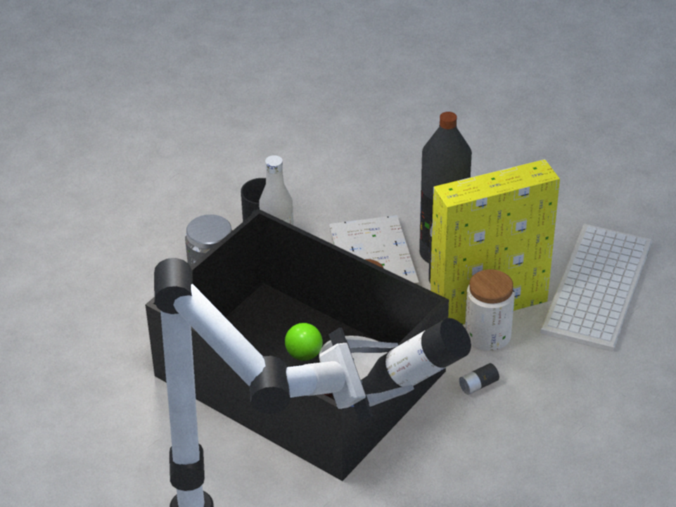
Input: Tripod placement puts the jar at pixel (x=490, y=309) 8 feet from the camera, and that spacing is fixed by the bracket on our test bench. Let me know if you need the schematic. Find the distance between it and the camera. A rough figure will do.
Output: It's 8 feet away.
